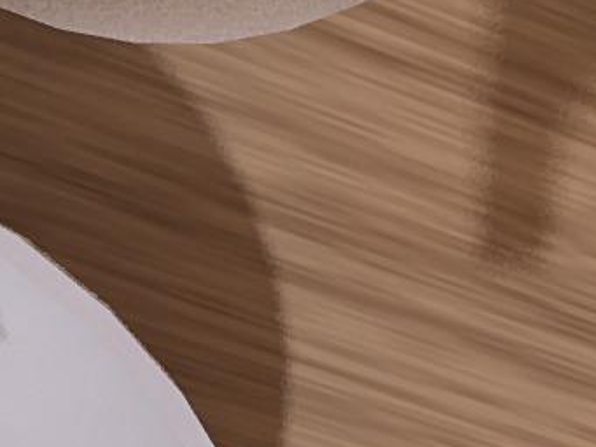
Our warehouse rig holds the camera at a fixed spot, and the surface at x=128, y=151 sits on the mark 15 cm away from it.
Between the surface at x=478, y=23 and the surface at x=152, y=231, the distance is 5.7 cm.
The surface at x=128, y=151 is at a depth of 15 cm.
